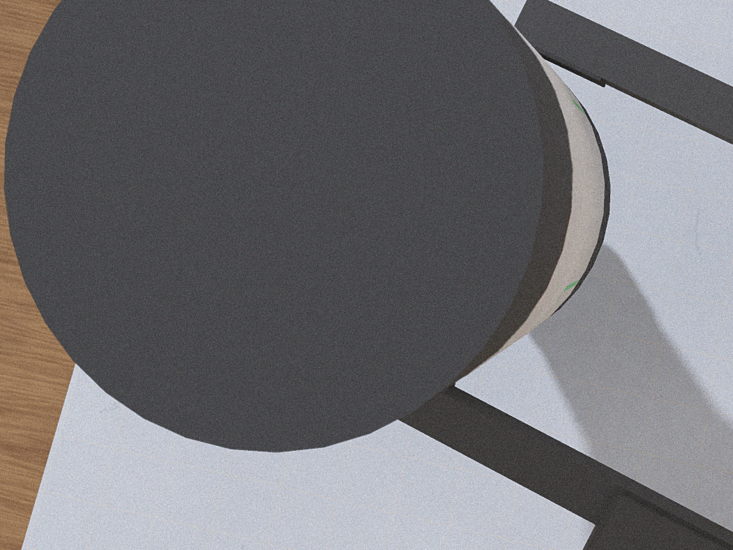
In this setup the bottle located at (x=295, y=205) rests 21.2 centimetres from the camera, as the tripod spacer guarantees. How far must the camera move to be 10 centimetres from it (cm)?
11.2
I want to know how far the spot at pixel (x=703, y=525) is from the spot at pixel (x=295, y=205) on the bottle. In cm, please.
17.3
